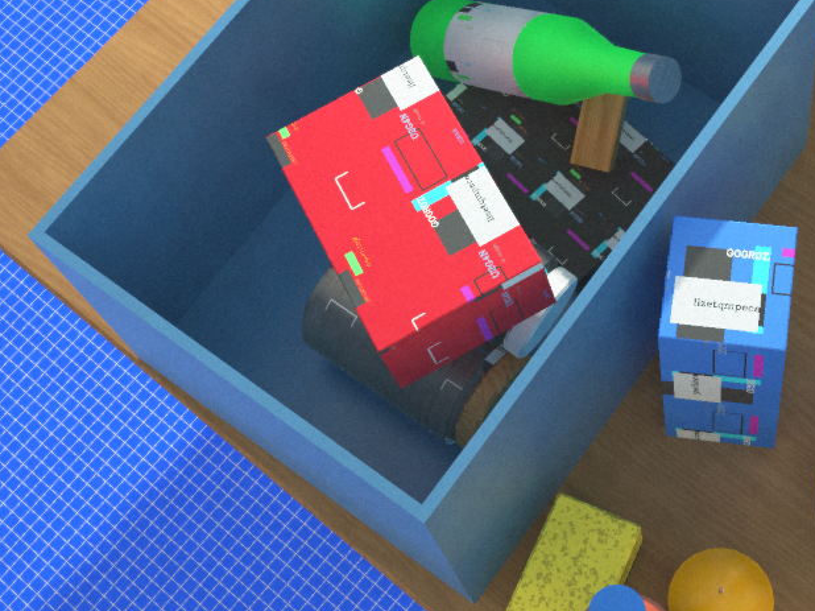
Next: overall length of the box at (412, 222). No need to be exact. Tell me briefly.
Approximately 17 cm.
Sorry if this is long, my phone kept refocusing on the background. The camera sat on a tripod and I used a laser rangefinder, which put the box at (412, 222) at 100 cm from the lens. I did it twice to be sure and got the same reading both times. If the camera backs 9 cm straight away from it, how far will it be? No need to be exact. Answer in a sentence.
Going by the figure you gave, it's 109 cm.
